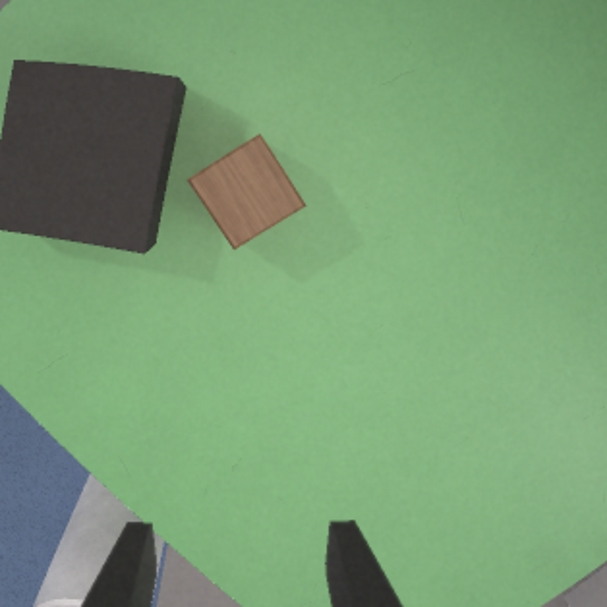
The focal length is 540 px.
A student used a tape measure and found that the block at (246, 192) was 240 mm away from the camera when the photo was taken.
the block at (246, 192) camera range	240 mm
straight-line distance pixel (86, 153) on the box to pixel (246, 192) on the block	76 mm
